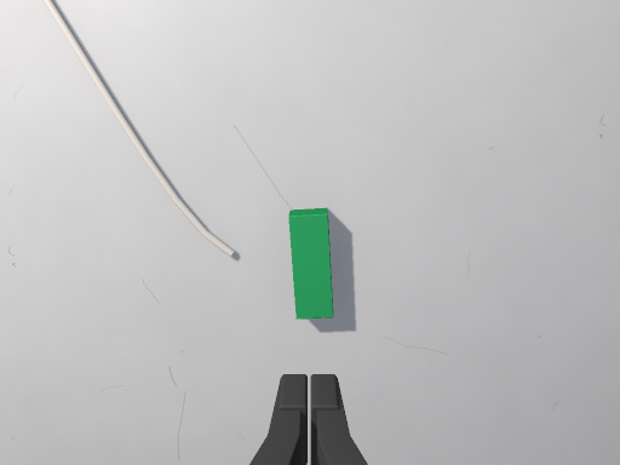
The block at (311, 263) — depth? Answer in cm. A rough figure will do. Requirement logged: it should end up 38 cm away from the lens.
30
